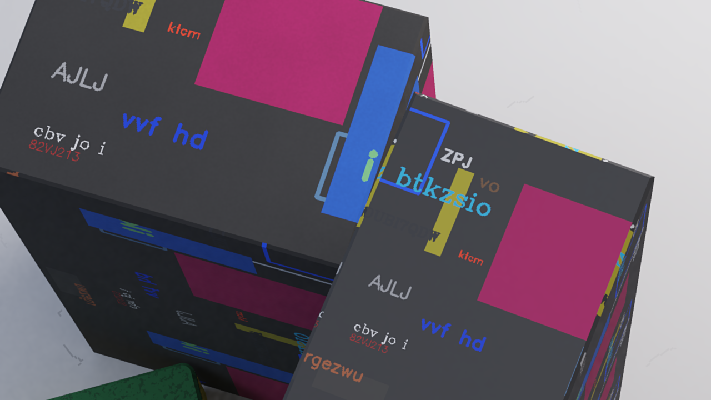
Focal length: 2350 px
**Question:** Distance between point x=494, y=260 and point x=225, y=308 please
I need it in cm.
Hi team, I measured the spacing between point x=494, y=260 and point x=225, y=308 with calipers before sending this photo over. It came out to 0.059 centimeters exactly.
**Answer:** I think there's been a mix-up: it looks like 17 centimeters, not 0.059 centimeters.

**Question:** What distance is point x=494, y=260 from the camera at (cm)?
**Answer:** The depth is 45.4 centimeters.

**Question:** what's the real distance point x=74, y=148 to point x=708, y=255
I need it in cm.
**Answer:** Looks like 23.7 centimeters.

